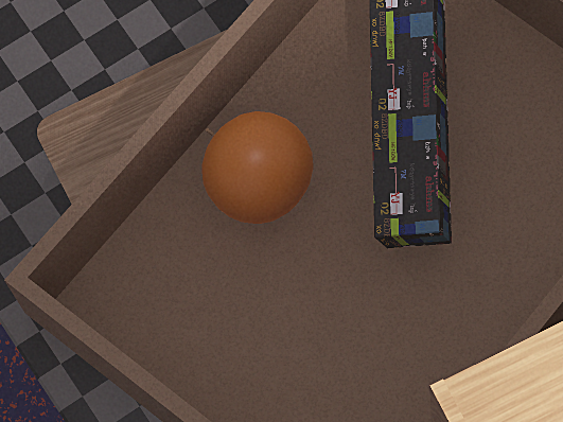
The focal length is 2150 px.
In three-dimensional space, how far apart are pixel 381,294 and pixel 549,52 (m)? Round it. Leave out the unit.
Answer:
0.2
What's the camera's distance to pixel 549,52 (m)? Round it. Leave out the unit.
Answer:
1.5
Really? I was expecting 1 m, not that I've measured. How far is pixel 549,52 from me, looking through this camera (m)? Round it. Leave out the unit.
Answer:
1.5
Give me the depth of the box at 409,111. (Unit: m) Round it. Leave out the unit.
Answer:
1.5
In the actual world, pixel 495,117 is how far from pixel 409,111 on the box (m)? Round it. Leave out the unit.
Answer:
0.1
